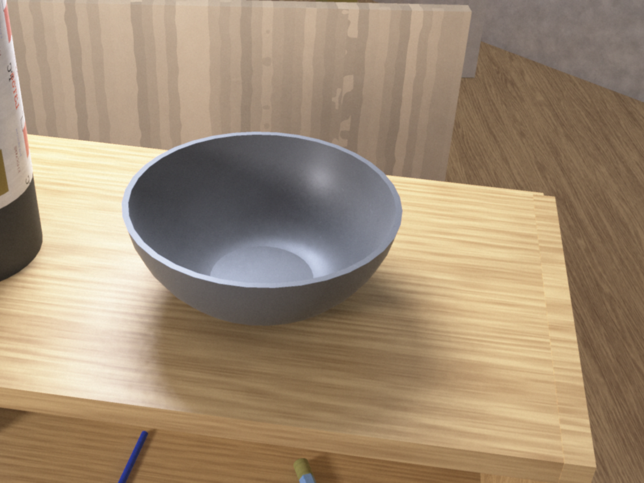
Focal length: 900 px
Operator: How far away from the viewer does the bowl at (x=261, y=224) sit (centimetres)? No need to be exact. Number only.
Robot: 48
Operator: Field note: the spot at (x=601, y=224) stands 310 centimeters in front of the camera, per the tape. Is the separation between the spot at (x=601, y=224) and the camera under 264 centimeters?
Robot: no
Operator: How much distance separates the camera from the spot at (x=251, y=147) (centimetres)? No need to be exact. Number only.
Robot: 50
